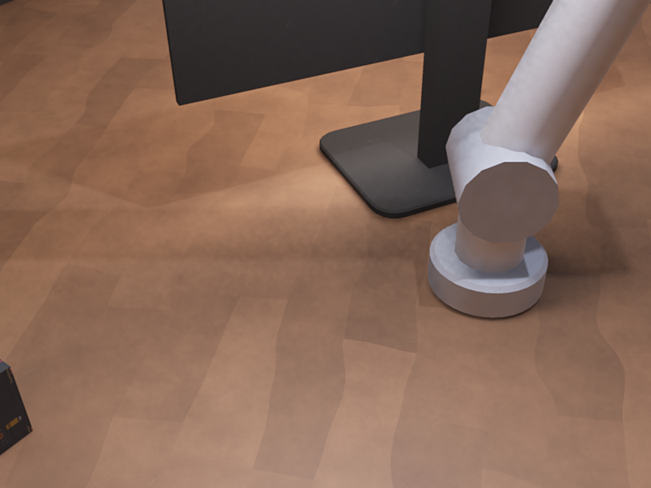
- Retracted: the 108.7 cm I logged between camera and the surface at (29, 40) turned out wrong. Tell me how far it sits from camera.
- 114.1 cm
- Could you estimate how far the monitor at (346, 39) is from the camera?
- 75.8 cm
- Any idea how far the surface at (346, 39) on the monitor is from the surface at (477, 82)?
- 14.8 cm
